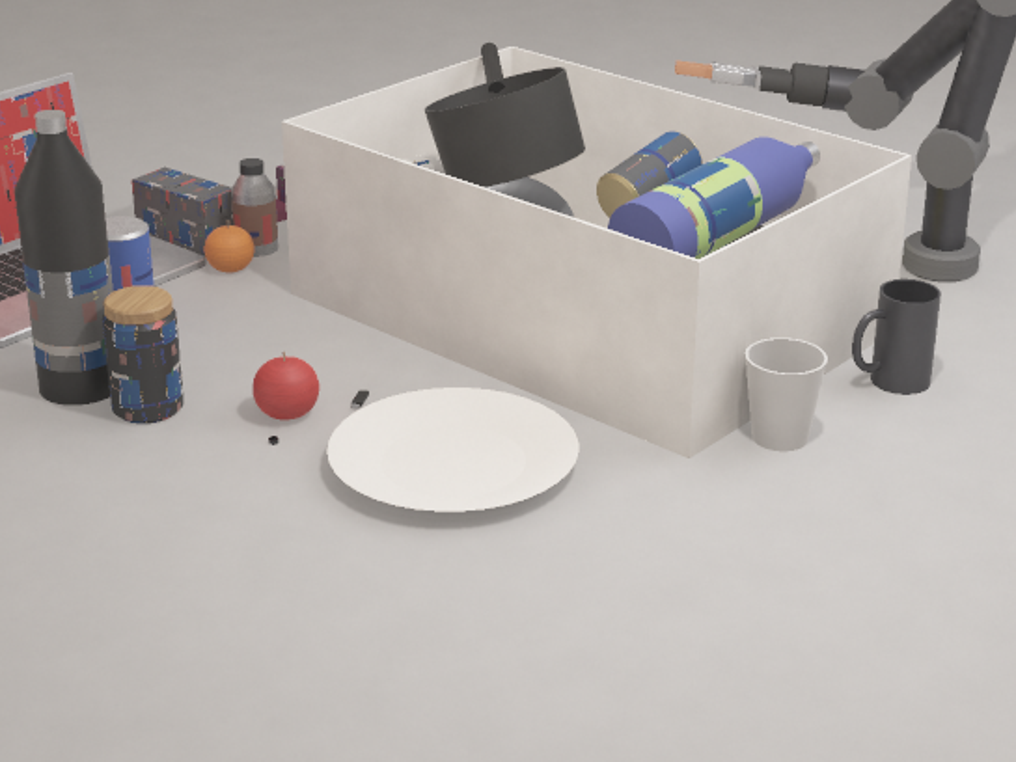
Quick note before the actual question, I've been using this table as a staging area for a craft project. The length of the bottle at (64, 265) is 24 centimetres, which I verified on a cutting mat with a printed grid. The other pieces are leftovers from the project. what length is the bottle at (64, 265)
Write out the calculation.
Physical size = 24.0 cm (given)
There's nothing to calculate: the length is 24.0 cm.
